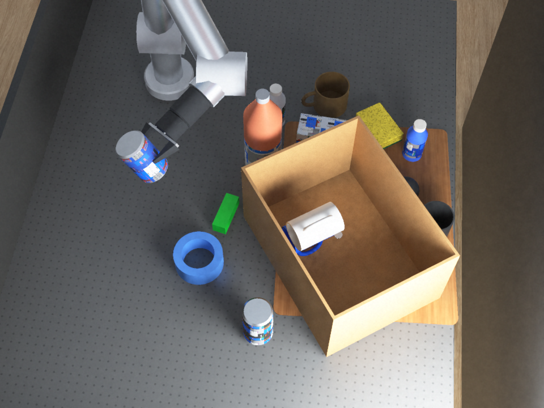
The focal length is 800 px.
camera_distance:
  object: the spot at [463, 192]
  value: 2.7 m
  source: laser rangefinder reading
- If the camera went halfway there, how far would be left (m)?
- 1.35 m
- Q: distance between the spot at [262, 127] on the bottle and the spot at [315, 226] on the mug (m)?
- 0.26 m
